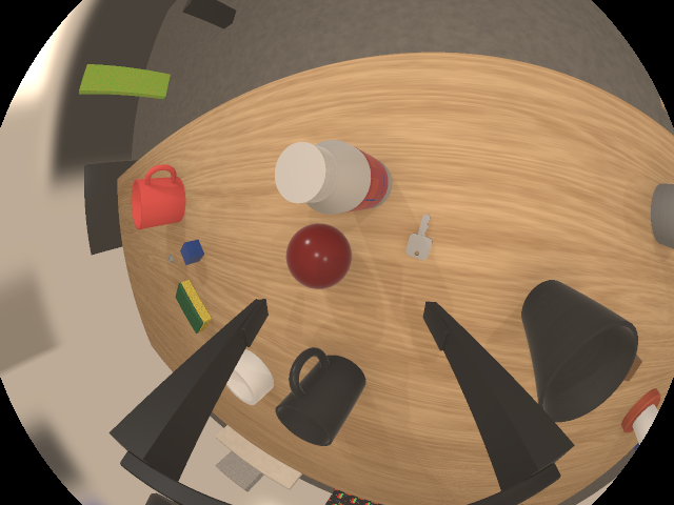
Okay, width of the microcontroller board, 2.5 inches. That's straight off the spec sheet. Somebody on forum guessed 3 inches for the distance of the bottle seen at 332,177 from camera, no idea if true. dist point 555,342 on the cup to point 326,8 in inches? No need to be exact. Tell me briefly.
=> roughly 65 inches
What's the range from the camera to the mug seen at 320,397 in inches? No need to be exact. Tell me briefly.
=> Maybe 7 inches.
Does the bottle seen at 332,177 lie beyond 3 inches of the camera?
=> Yes
